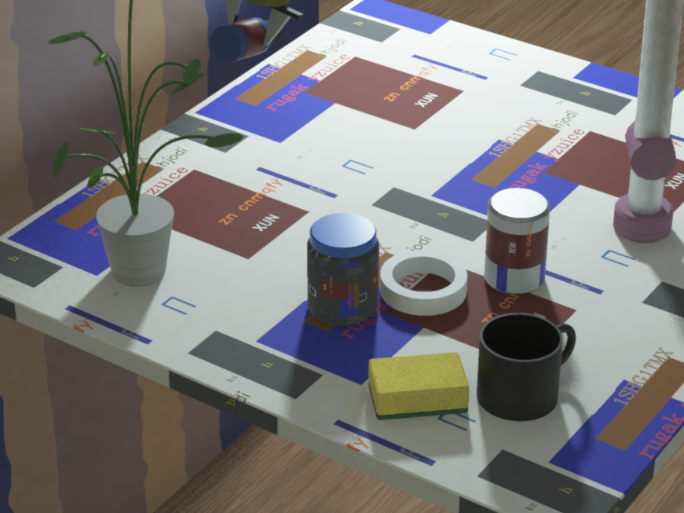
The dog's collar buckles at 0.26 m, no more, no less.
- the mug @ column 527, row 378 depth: 2.12 m
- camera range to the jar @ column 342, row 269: 2.24 m
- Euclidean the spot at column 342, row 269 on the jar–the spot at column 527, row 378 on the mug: 0.27 m
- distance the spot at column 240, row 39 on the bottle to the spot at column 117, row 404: 0.88 m
